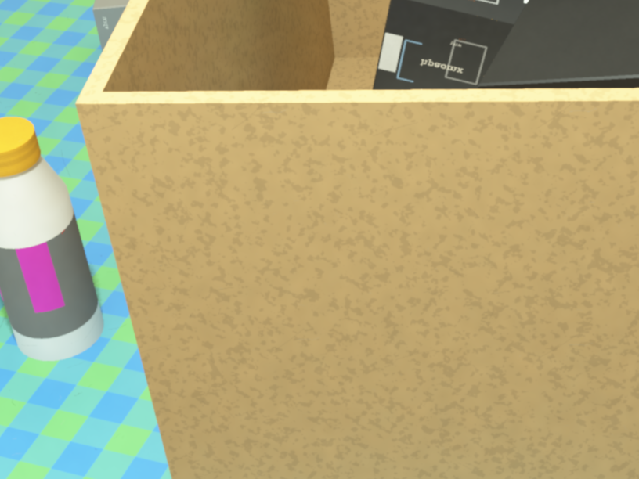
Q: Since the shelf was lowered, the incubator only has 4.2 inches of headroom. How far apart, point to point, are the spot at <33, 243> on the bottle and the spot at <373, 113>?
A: 10.2 inches
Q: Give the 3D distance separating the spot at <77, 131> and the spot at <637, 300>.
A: 18.6 inches
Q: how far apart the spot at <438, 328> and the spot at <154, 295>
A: 4.1 inches
